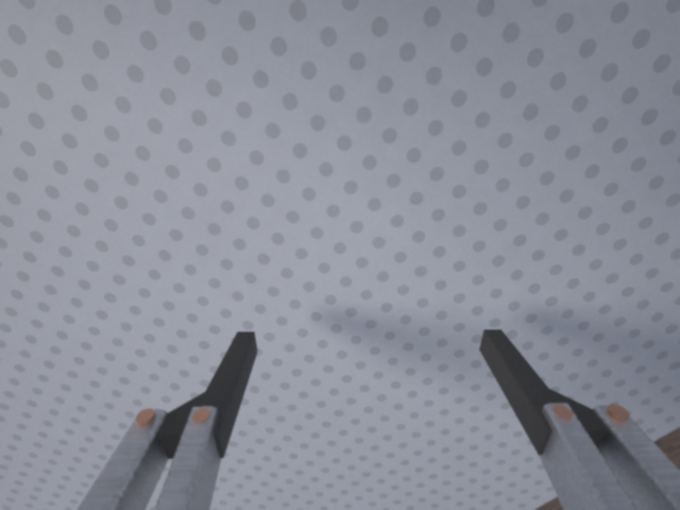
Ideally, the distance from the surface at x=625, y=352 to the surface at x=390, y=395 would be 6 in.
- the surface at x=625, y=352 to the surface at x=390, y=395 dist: 5 in
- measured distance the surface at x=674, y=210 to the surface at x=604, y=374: 3 in
